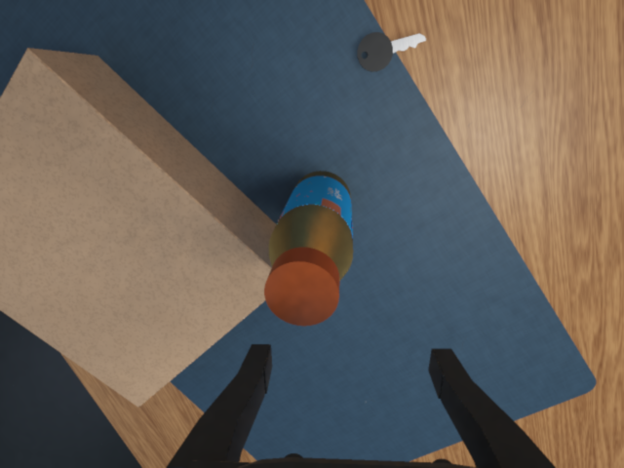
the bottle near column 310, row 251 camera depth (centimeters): 14
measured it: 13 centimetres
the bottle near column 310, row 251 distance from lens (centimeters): 13
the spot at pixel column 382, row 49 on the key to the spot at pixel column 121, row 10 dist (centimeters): 15
